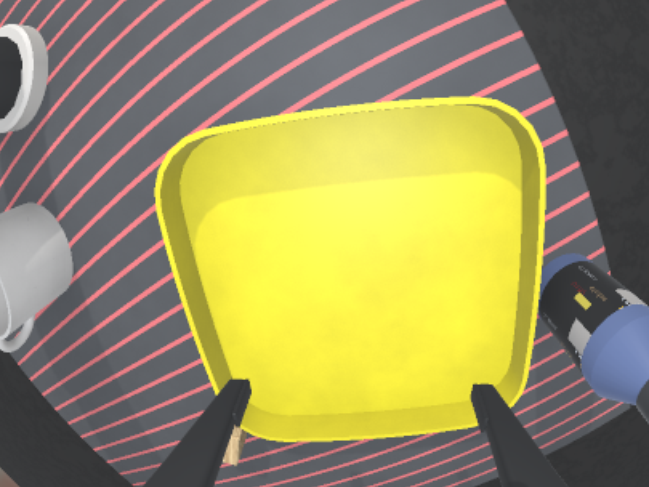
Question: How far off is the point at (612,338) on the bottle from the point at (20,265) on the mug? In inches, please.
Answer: ~14.7 in

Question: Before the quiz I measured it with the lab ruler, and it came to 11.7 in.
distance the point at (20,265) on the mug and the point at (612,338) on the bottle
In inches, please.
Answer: 11.7 in

